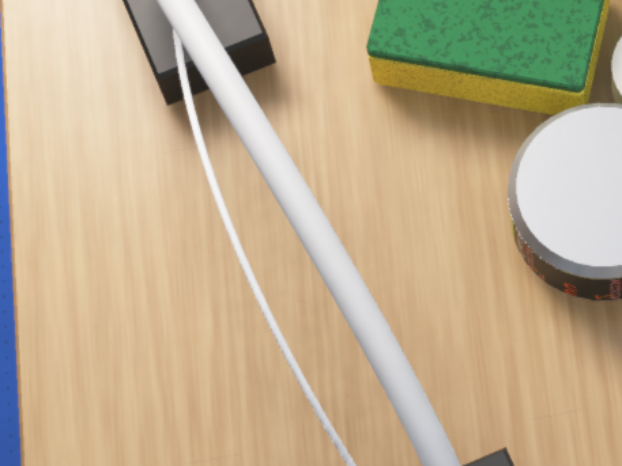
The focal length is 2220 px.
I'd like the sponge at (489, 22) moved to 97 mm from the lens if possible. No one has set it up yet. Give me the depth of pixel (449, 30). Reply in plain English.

The camera sees pixel (449, 30) at a depth of 1011 mm.

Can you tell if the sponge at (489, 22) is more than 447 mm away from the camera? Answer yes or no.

Yes.

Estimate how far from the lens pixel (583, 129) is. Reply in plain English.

In camera coordinates, pixel (583, 129) has a depth of 982 mm.

